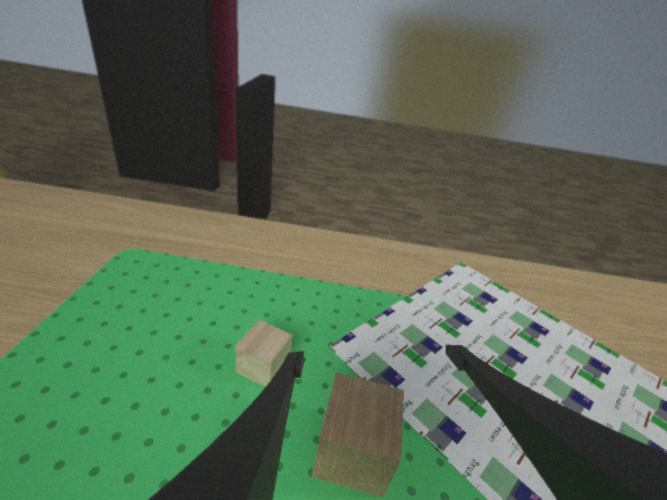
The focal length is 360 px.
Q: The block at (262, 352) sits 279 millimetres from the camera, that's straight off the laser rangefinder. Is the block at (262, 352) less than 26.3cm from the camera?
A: no
